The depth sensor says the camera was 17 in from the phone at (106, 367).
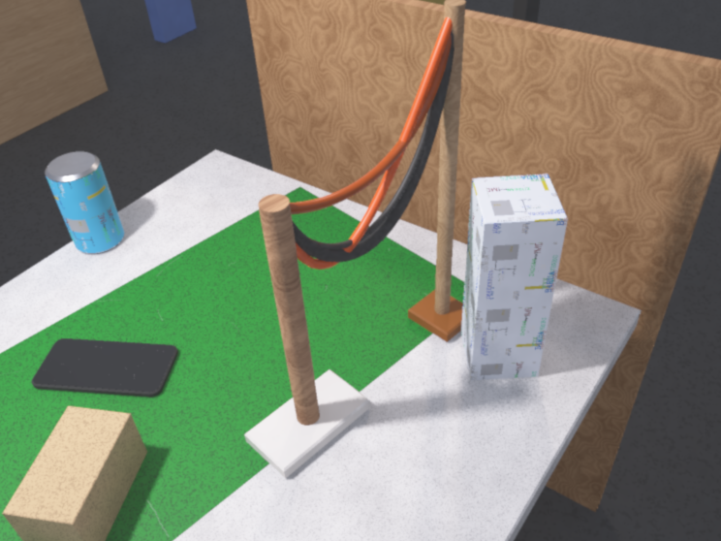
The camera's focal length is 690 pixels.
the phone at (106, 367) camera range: 17 in.
